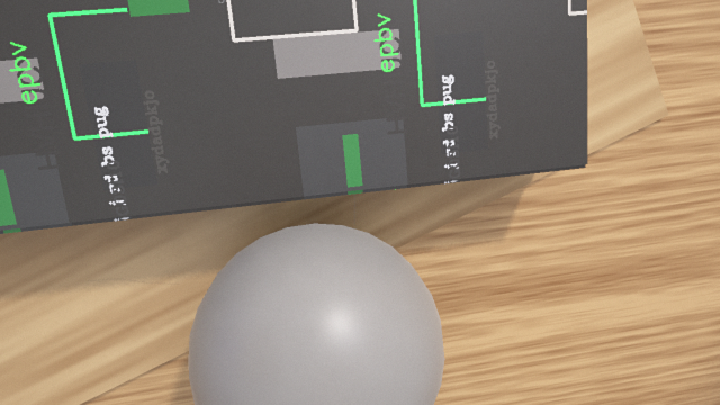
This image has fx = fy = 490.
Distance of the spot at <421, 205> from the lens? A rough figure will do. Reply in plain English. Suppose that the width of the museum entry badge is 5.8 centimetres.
The z-distance from the camera to the spot at <421, 205> is 15 centimetres.
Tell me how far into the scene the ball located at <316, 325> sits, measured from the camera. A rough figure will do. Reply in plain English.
The scene depth at the ball located at <316, 325> is 9 centimetres.
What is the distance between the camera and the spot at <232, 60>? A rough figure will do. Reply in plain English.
Relative to the camera, the spot at <232, 60> sits at a depth of 11 centimetres.
